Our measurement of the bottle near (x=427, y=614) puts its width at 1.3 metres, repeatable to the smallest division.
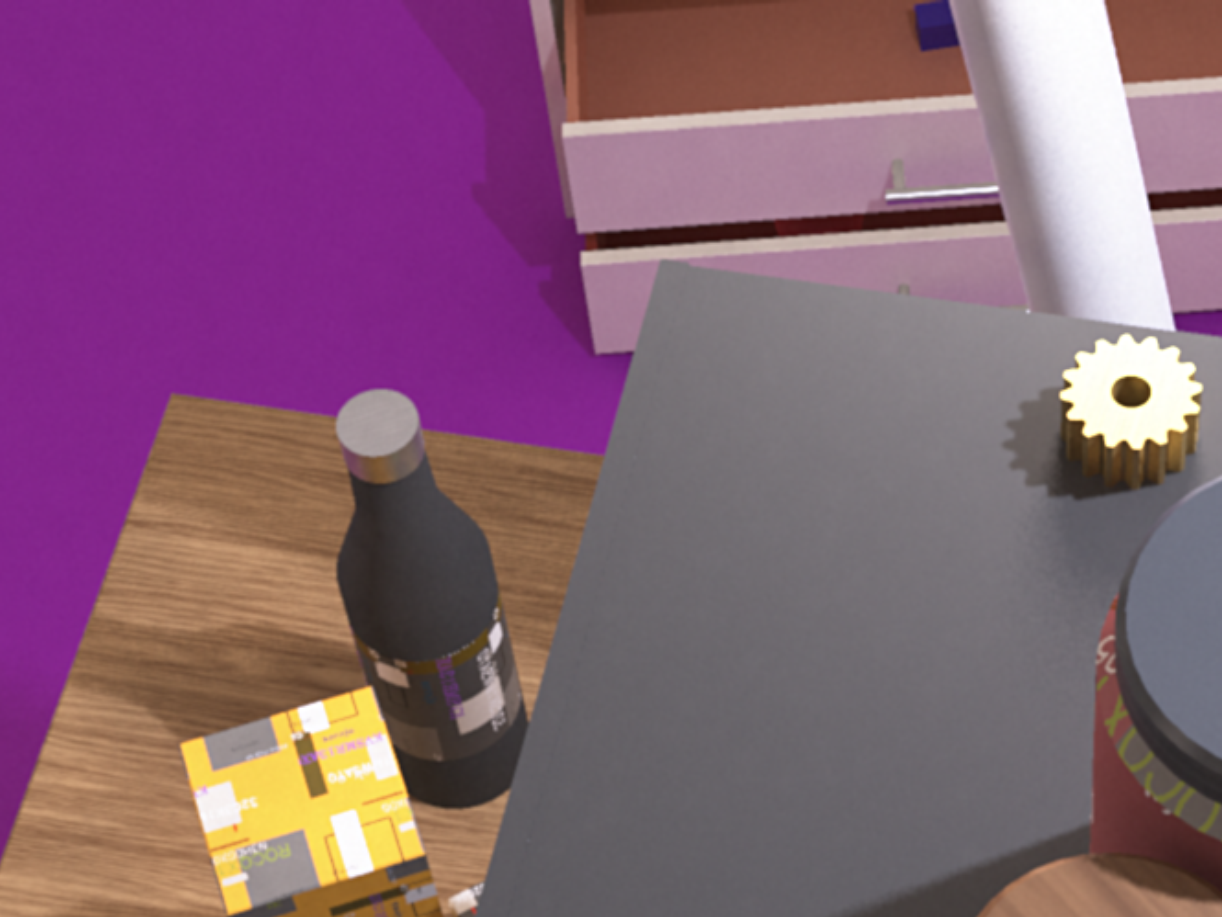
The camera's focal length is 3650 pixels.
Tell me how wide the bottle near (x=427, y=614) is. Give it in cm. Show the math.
1.3 metres can't be right, so I'll go by the picture.
Depth ≈ 140.2 cm
Endpoints: (348, 617), (497, 580)
Span in the image = √((497 − 348)² + (617 − 580)²) = 154 px
True span = depth × span in the image / focal length = 140.2 × 154 / 3650 = 5.9 cm
